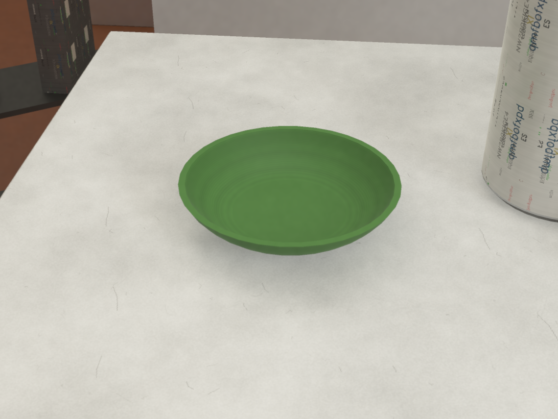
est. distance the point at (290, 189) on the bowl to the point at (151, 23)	240.6 cm
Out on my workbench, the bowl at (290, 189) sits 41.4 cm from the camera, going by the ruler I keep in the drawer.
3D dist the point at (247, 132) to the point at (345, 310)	12.2 cm
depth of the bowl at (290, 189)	41.4 cm
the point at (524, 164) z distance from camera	38.9 cm
